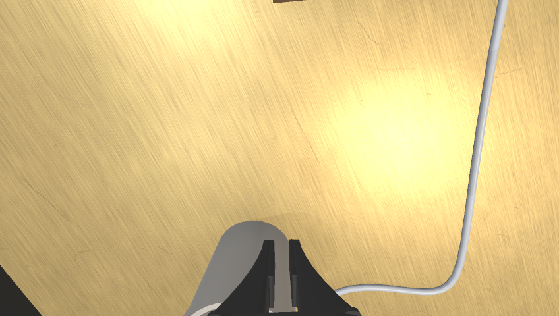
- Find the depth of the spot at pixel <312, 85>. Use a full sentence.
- The spot at pixel <312, 85> sits 0.176 metres from the camera.
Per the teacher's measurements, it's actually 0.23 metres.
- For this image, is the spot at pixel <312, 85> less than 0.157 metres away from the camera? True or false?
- False
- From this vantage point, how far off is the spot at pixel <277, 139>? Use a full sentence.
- Relative to the camera, the spot at pixel <277, 139> sits at a depth of 0.243 metres.
